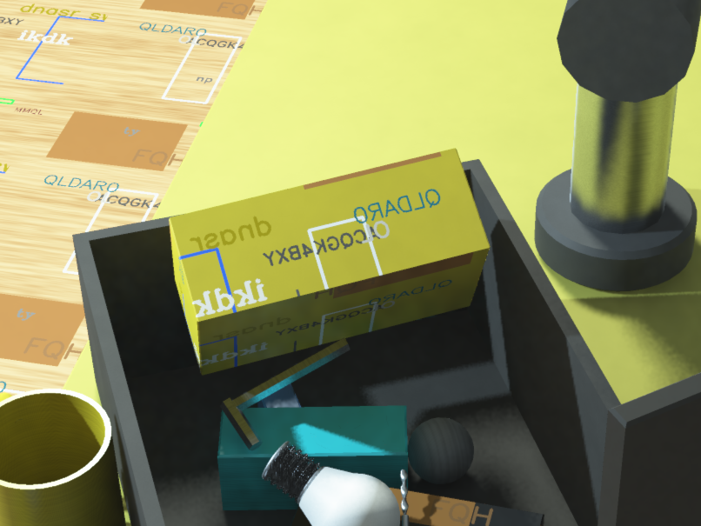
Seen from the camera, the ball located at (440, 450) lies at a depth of 104.3 centimetres.
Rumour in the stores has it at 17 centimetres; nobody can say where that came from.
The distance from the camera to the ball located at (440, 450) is 104.3 centimetres.
